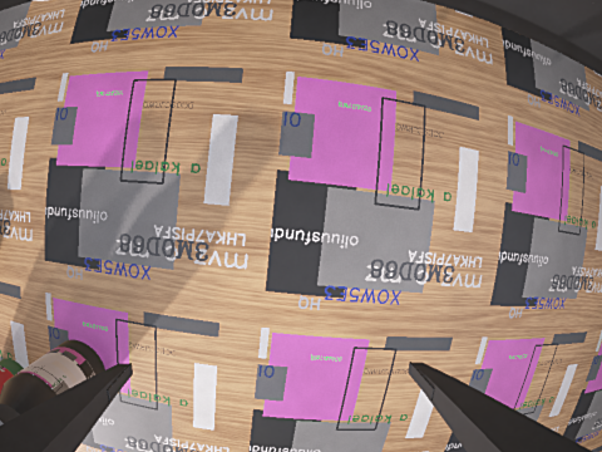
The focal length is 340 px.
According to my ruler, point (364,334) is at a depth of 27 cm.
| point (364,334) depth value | 27 cm |
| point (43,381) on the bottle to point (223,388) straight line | 15 cm |
